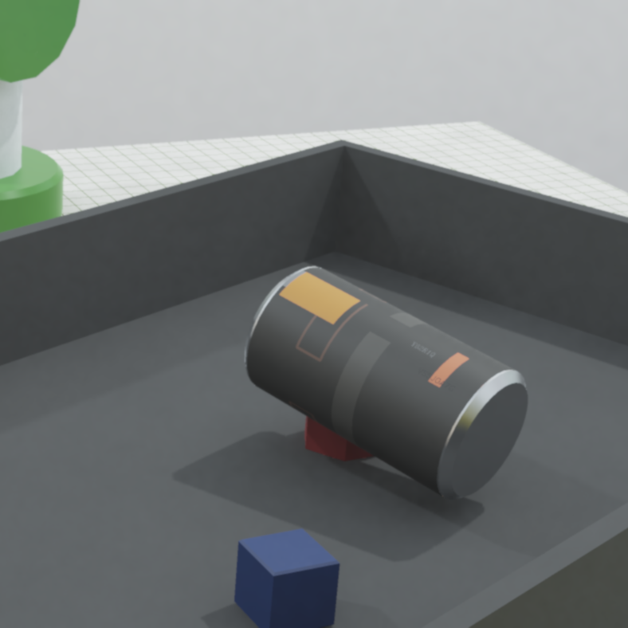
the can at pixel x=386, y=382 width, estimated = 2.5in
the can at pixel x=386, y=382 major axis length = 5.2in
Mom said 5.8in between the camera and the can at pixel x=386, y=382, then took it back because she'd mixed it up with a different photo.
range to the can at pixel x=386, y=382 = 31.1in
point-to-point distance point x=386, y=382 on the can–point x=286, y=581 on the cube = 5.2in
